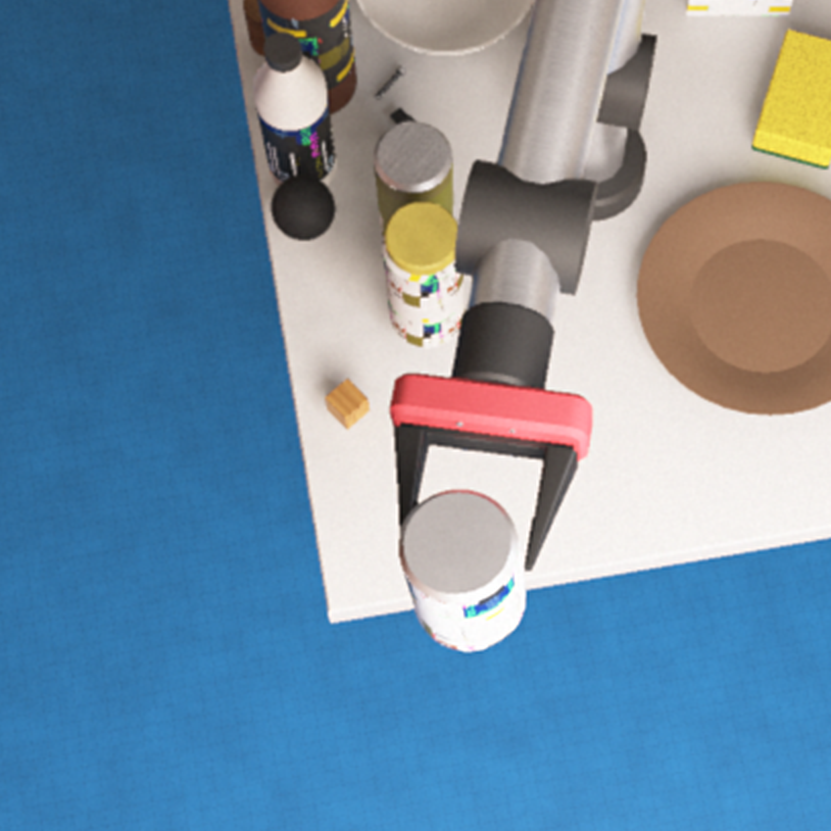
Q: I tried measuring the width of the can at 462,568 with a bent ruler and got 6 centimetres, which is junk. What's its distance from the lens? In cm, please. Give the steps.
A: Physical span ≈ 6.9 cm
Opposite edges: (406, 577), (519, 561)
Span in the image = √((519 - 406)² + (577 - 561)²) = 114 px
Focal length ≈ 1910 px
Depth = focal length · physical span / span in the image = 1910 · 6.9 / 114 = 115.6 cm
